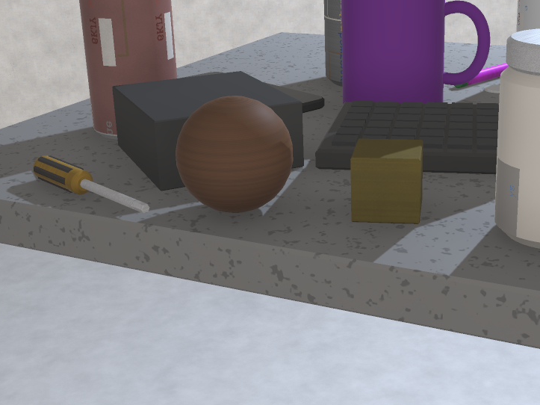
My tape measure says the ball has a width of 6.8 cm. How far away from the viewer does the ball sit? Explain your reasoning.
Real size = 6.8 cm (as stated)
Endpoints: (175, 154), (292, 154)
Apparent size = 292 - 175 = 117 px
Focal length ≈ 870 px
Depth = focal length * real size / apparent size = 870 * 6.8 / 117 = 50.6 cm
